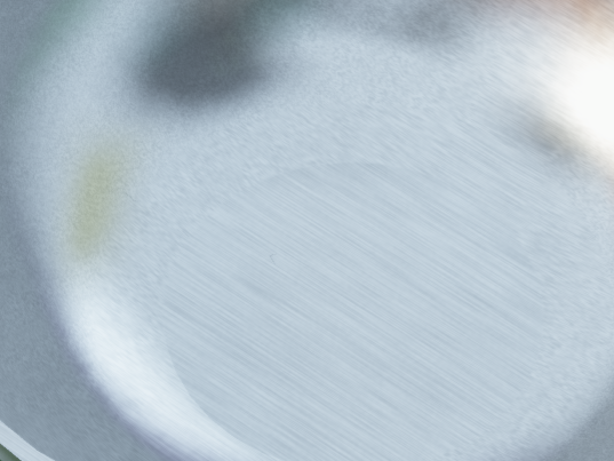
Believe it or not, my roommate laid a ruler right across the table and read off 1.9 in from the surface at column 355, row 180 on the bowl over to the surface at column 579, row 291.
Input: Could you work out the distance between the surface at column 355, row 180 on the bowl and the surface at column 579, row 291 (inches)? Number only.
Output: 1.9
